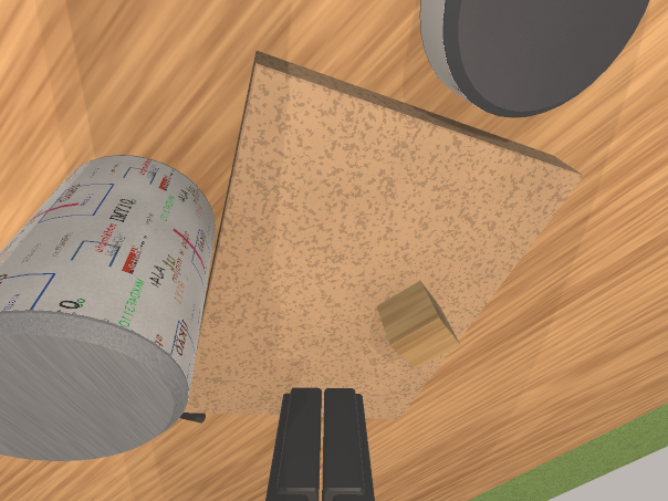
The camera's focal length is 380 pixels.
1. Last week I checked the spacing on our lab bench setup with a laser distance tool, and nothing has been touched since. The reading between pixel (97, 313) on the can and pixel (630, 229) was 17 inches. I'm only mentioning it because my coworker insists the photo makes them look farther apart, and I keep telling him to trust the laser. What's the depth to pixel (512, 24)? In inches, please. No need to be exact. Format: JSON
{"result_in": 7}
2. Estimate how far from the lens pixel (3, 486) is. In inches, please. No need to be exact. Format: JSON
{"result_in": 18}
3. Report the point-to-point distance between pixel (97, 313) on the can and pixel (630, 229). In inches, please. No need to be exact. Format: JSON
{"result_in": 17}
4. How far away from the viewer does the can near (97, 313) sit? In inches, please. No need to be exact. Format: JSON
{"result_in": 6}
